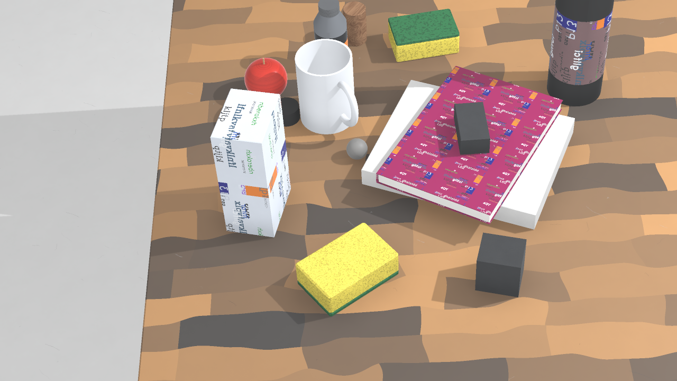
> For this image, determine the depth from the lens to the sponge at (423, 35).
175 centimetres
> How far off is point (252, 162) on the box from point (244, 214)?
10 centimetres
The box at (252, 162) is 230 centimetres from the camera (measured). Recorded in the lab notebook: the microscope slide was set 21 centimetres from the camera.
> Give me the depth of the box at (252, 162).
230 centimetres
